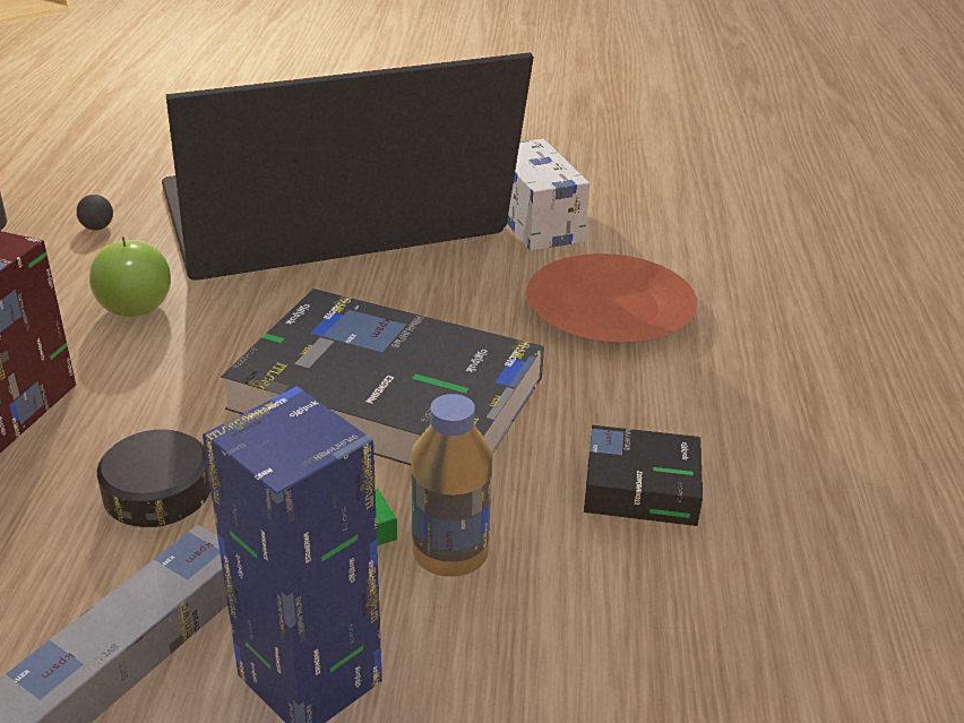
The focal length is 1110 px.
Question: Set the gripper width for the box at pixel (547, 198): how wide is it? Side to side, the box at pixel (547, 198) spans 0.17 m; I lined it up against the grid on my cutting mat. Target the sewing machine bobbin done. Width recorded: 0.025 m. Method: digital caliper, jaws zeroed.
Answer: 0.17 m

